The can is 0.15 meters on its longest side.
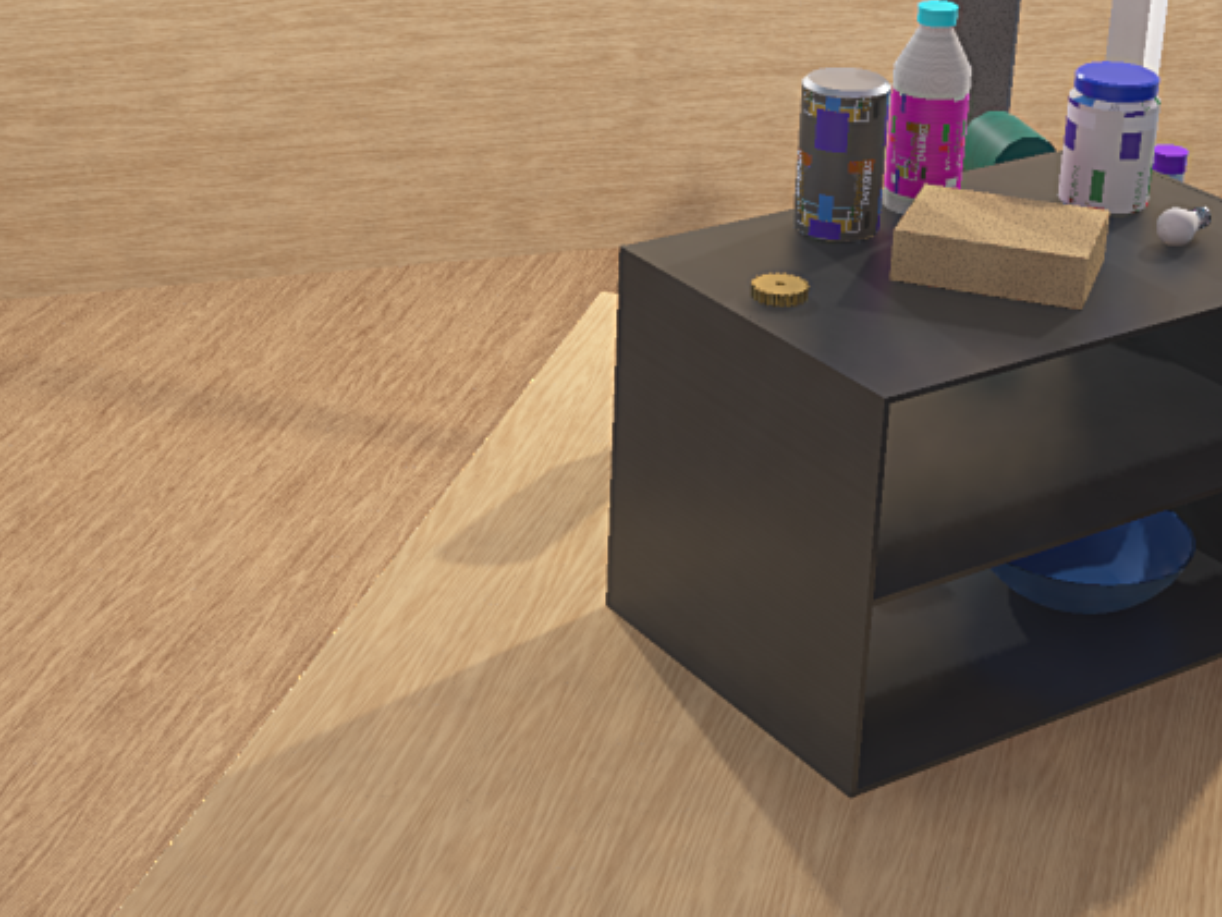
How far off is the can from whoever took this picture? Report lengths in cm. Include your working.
True size = 15.0 cm (from the question)
Endpoints: (834, 243), (847, 67)
Size in the image = √((847 - 834)² + (243 - 67)²) = 176 px
Focal length ≈ 2400 px
Depth = focal length × true size / size in the image = 2400 × 15.0 / 176 = 204.5 cm
